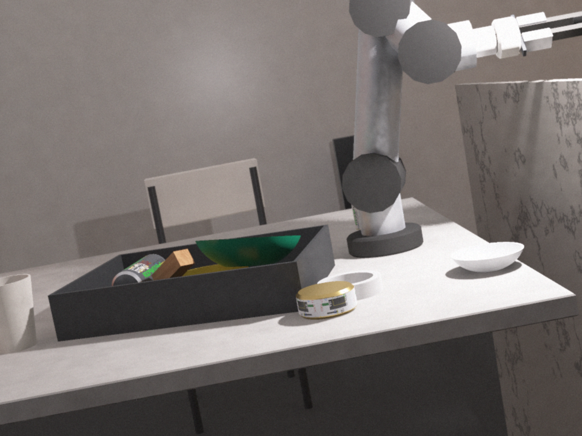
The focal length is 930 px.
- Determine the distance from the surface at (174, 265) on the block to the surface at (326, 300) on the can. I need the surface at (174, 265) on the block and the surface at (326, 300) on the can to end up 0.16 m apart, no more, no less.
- 0.28 m
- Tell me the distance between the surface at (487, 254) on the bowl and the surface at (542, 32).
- 0.4 m
